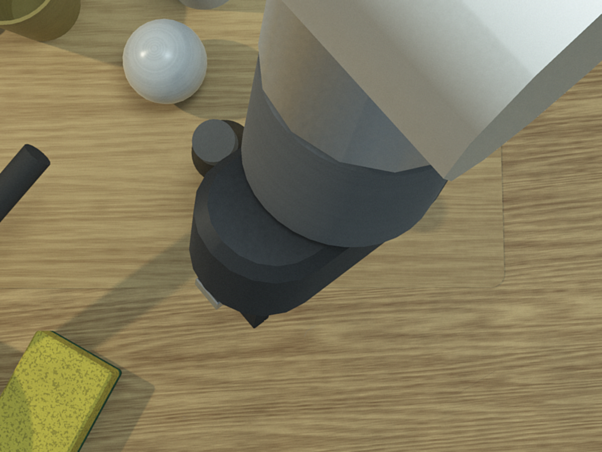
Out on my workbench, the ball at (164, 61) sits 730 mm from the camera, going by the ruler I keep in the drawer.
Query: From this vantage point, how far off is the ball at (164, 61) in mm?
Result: 730
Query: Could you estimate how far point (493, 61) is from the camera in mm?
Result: 175
